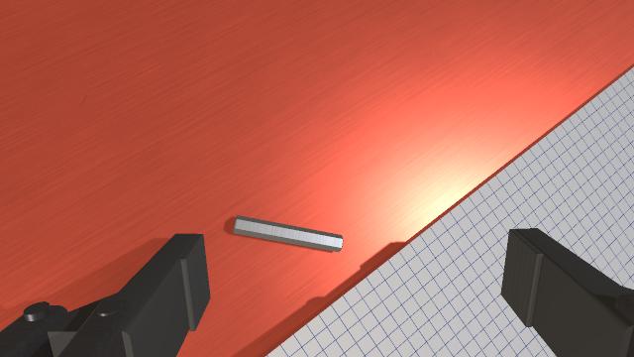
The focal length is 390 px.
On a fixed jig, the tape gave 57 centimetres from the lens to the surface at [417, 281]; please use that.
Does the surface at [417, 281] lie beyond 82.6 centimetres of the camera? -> Nope
